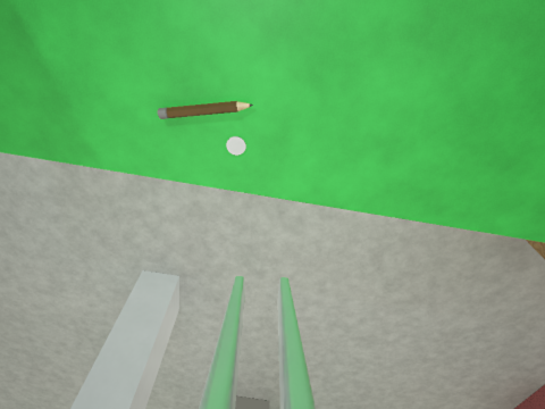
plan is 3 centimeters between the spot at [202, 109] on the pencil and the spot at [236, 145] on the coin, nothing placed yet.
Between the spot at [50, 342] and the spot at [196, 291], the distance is 115 centimeters.
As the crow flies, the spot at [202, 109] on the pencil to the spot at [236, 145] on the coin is 5 centimeters.
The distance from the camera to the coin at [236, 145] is 31 centimeters.
